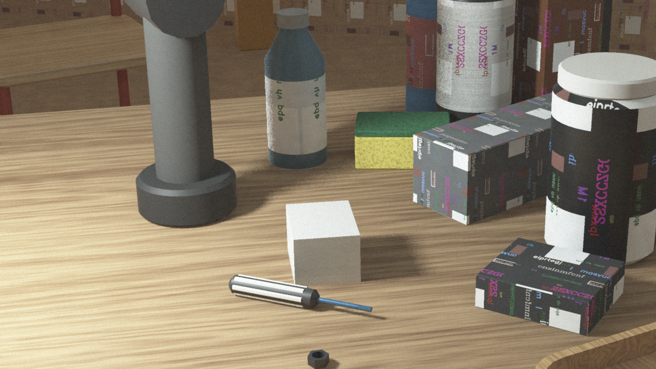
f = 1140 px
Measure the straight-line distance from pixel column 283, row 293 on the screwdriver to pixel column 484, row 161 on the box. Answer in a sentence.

It comes to 22.8 cm.

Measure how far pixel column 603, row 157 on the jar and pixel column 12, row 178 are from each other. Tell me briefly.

Straight line: 56.6 cm.

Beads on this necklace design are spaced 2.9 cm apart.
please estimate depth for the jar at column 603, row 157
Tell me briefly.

About 85.5 cm from the camera.

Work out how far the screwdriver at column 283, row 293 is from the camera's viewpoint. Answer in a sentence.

That's 84.2 cm.

